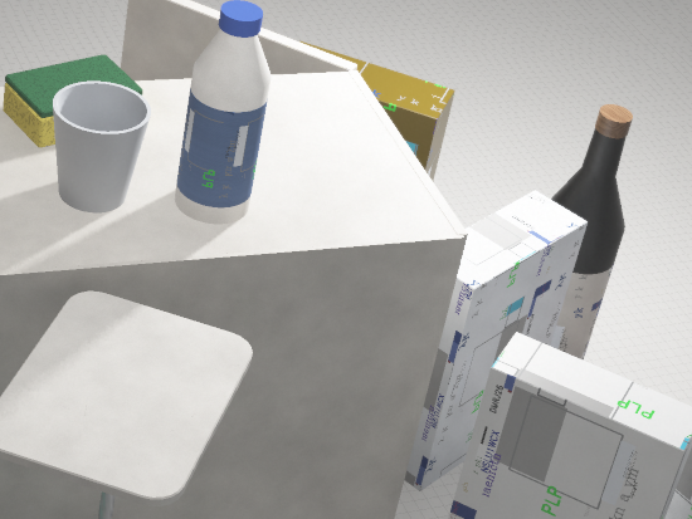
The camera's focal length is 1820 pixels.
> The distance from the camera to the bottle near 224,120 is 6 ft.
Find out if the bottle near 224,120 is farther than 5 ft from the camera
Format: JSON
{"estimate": true}
